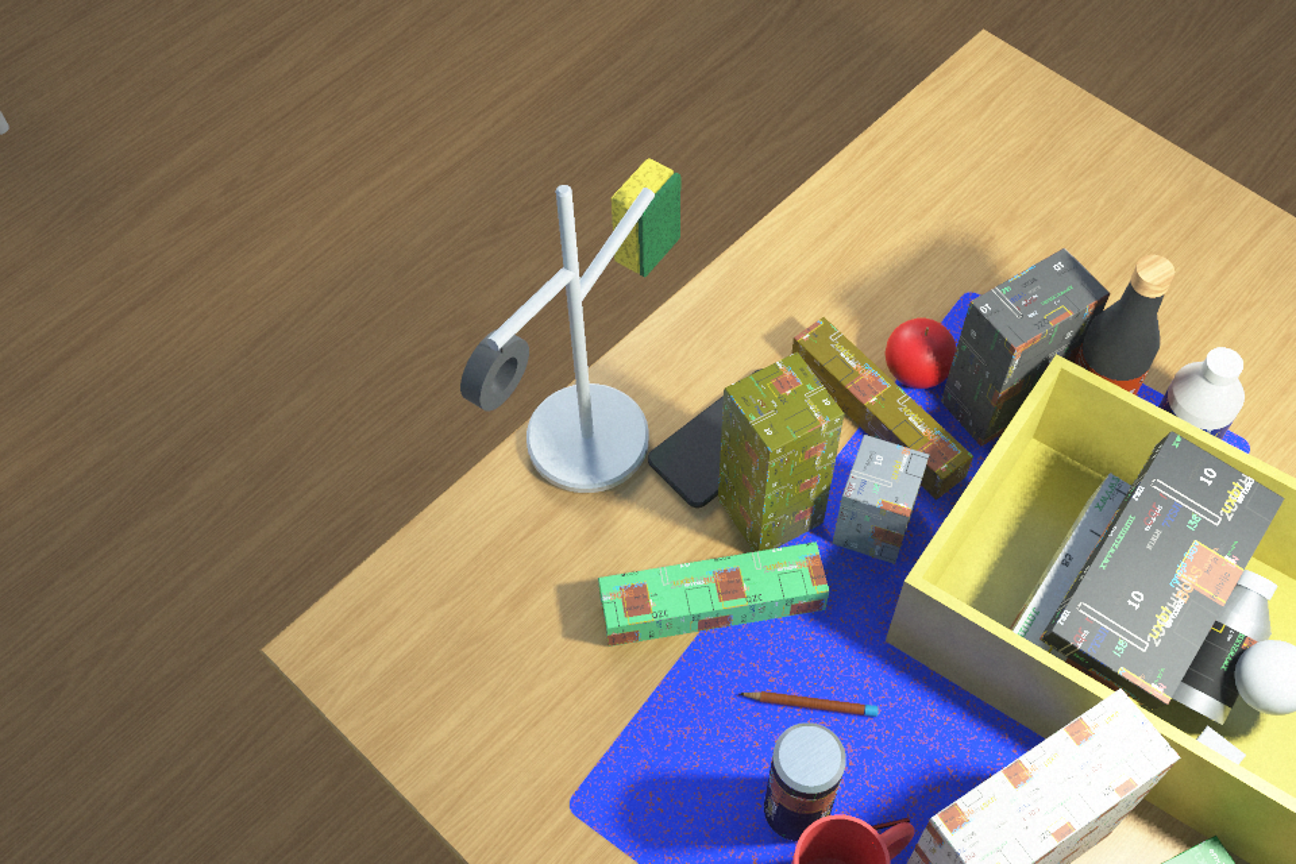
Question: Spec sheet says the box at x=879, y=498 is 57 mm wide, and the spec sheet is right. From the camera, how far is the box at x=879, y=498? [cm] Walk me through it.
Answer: Actual span ≈ 5.7 cm (from the question)
Edges: (845, 488), (911, 509)
Span in the image = sqrt((911 - 845)^2 + (509 - 488)^2) = 69 px
Focal length ≈ 1460 px
Distance = focal length * actual span / span in the image = 1460 * 5.7 / 69 = 120.6 cm
